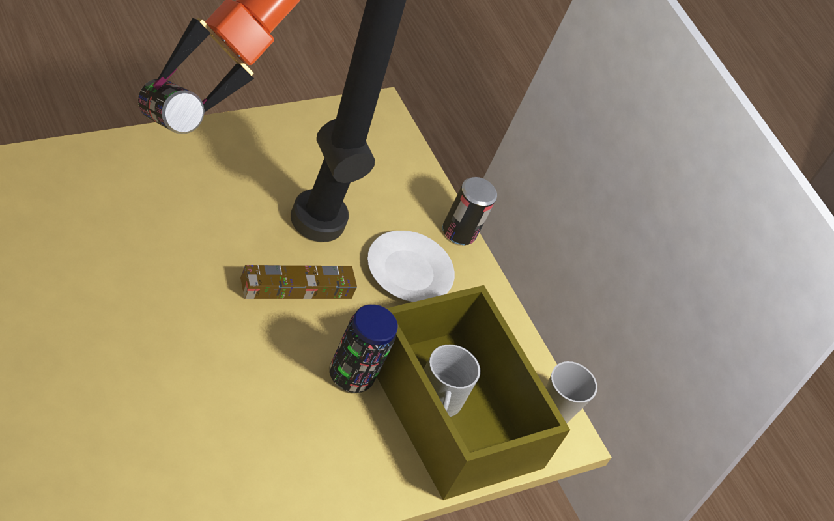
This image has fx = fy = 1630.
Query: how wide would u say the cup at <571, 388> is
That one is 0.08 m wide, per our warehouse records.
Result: 0.08 m.
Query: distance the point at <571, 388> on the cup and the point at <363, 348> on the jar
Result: 0.38 m.
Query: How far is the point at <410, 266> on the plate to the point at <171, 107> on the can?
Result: 0.61 m.
